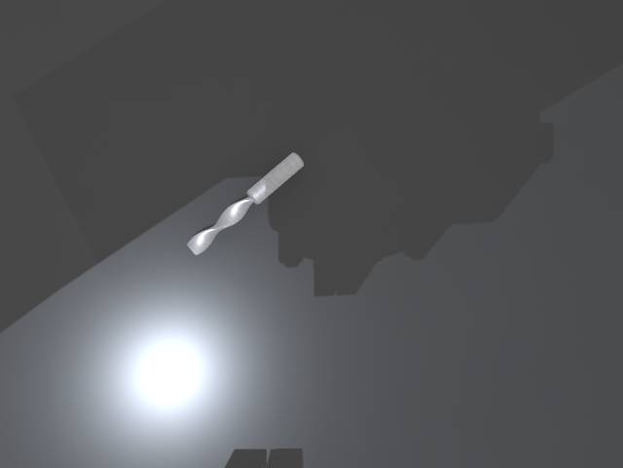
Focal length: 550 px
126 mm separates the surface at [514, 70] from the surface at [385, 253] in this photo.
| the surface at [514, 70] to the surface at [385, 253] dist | 126 mm |
